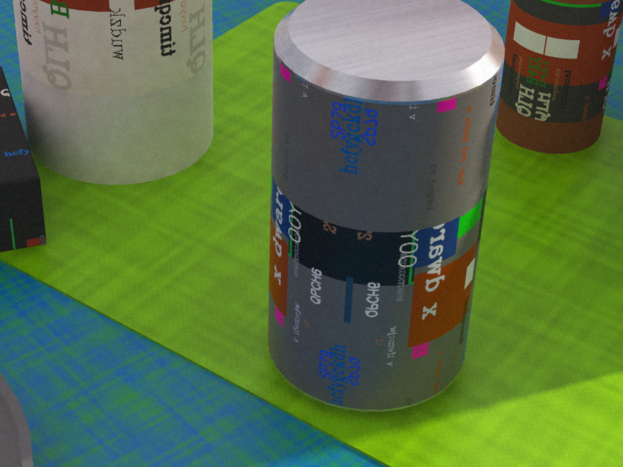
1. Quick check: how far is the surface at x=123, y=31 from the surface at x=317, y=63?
I get 14.5cm.
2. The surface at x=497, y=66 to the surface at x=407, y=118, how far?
Approximately 3.3cm.
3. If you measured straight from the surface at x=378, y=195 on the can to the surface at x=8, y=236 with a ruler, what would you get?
I get 17.1cm.
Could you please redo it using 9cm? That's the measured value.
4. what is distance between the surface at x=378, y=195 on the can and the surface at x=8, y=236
You said it's 9cm.
